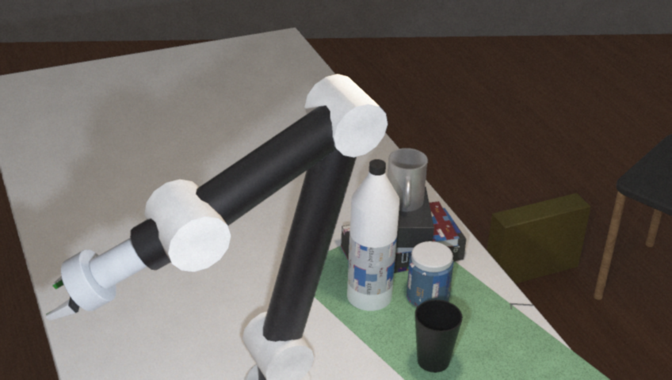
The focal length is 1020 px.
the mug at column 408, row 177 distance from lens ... 1.96m.
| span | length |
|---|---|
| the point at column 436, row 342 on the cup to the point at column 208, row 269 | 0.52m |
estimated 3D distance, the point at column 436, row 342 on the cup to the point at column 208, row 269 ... 0.52m.
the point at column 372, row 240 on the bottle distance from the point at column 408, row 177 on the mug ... 0.17m.
